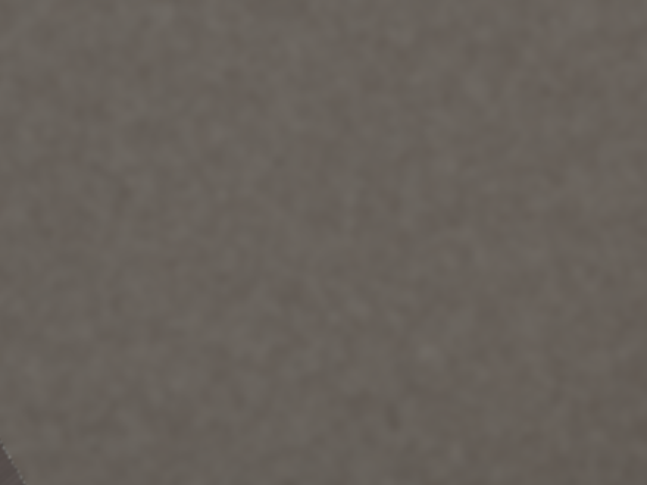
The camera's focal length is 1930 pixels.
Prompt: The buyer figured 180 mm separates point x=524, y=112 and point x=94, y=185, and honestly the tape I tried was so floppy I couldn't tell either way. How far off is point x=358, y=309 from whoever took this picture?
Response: The camera depth at point x=358, y=309 is 568 mm.

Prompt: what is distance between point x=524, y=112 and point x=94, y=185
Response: The vector from point x=524, y=112 to point x=94, y=185 has a length of 135 mm.

